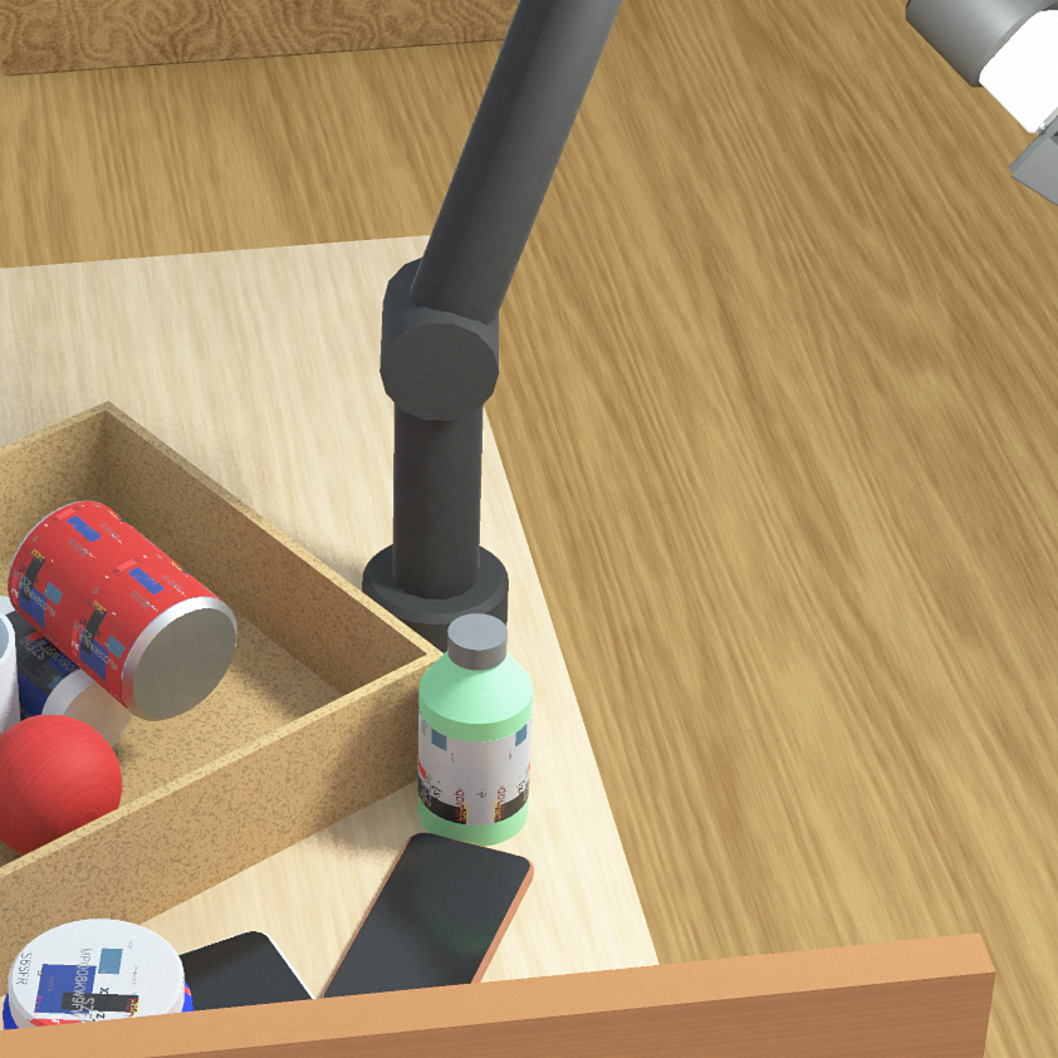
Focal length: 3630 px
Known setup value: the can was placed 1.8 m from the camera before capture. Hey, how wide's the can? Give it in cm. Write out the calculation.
Distance = 180.0 cm (given)
Edge pixels: (75, 662), (168, 556)
Apparent size = sqrt((168 - 75)**2 + (662 - 556)**2) = 141 px
Physical size = distance * apparent size / focal length = 180.0 * 141 / 3630 = 7.0 cm
